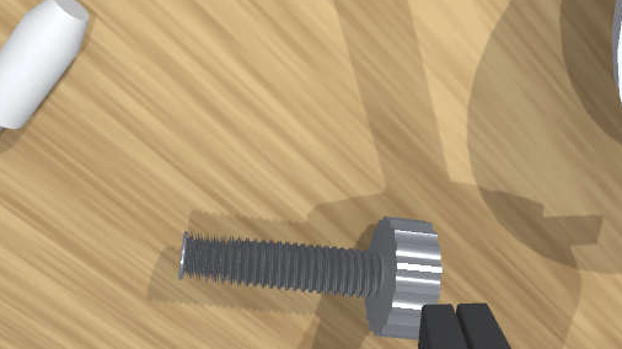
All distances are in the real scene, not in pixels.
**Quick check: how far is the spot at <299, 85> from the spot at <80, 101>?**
~2 in

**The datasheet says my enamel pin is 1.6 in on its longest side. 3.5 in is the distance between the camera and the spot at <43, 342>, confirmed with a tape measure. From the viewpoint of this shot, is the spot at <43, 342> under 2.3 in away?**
no

